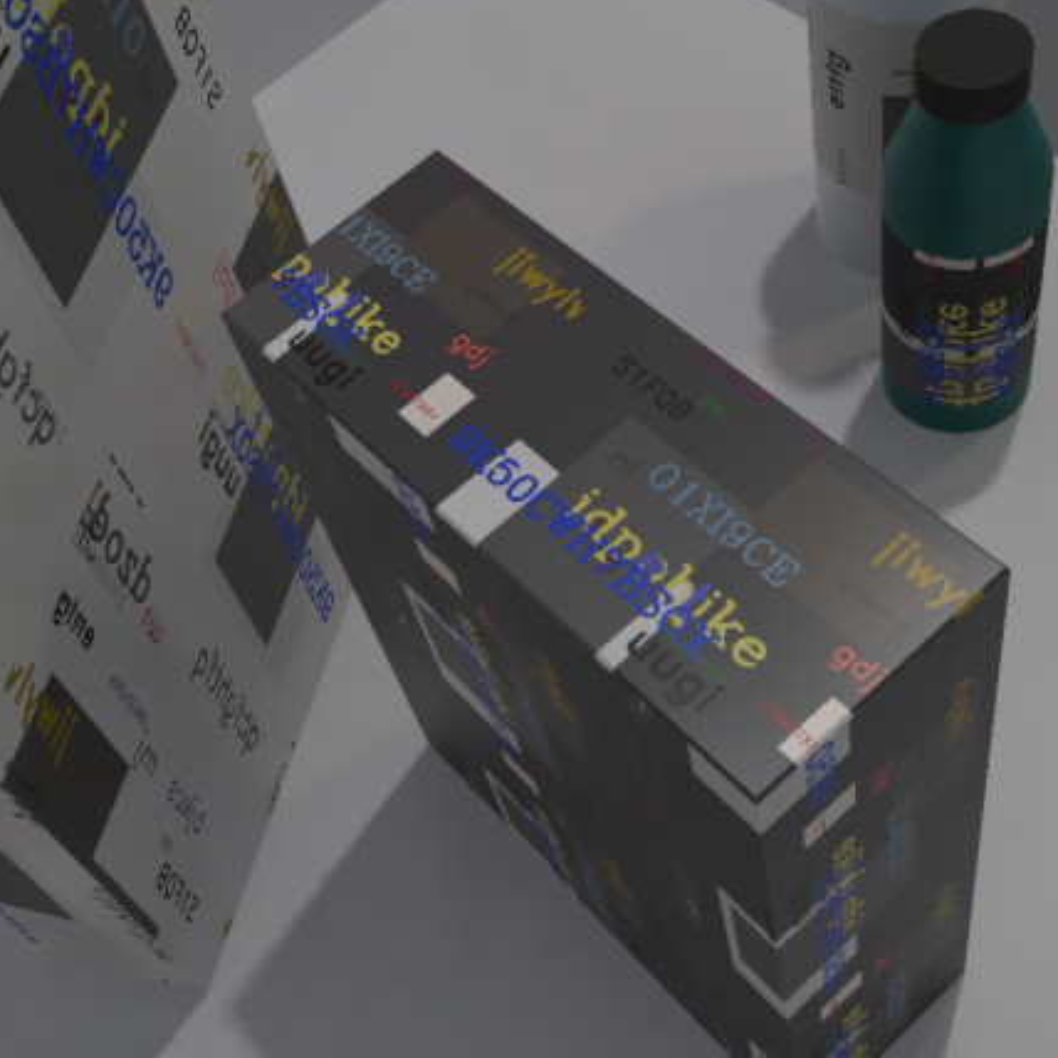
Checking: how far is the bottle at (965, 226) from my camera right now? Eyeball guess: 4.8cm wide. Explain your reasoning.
Real size ≈ 4.4 cm
Opposite edges: (883, 221), (1046, 221)
Apparent size = 1046 − 883 = 163 px
Focal length ≈ 1740 px
Distance = focal length × real size ÷ apparent size = 1740 × 4.4 ÷ 163 = 47.0 cm
